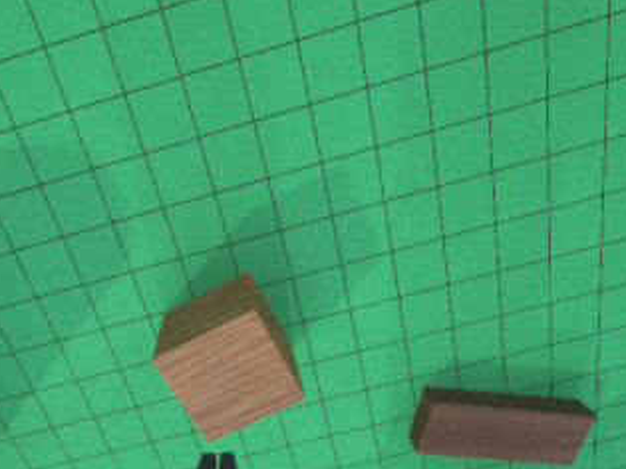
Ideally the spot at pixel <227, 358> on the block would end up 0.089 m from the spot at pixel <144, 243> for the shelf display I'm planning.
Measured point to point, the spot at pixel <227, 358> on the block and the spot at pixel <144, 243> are 0.069 m apart.
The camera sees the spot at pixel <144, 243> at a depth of 0.224 m.
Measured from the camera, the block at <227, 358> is 0.195 m away.
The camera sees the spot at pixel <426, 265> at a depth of 0.25 m.
